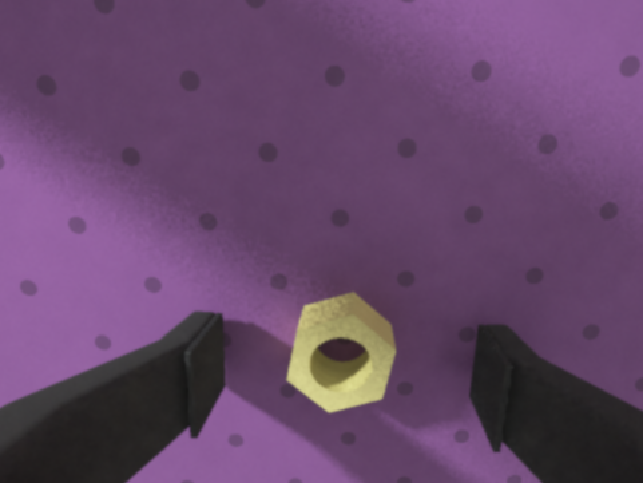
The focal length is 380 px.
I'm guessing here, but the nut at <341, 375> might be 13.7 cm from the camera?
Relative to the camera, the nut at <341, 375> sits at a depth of 10.8 cm.
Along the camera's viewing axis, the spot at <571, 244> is 9.8 cm out.
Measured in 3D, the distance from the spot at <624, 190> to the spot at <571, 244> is 1.9 cm.
